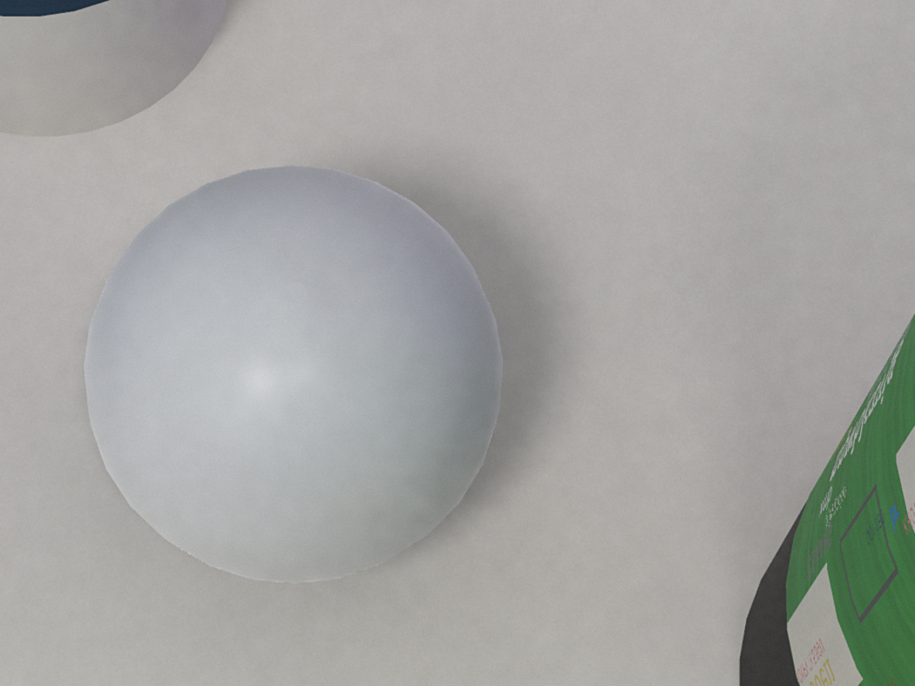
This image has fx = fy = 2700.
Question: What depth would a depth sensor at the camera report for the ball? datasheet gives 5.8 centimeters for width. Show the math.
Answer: Real size = 5.8 cm (your figure)
Edges: (87, 397), (500, 351)
Apparent size = sqrt((500 - 87)**2 + (397 - 351)**2) = 416 px
Depth = focal length * real size / apparent size = 2700 * 5.8 / 416 = 37.6 cm
